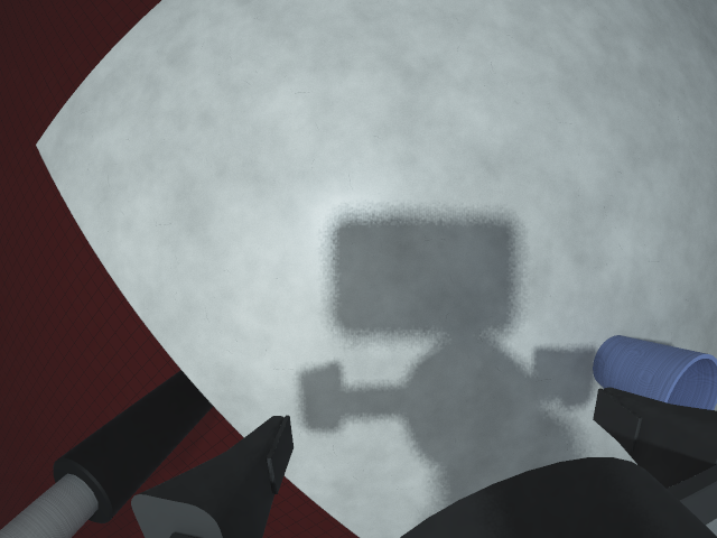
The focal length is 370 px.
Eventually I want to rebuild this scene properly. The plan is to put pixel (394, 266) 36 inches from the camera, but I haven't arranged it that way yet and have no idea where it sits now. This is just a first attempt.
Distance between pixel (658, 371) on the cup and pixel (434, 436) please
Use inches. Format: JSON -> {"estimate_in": 7.1}
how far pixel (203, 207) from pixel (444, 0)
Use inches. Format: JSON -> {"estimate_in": 10.4}
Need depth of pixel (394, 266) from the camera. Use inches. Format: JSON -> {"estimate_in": 10.5}
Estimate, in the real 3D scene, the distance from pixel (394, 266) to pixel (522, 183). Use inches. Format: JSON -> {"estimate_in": 4.7}
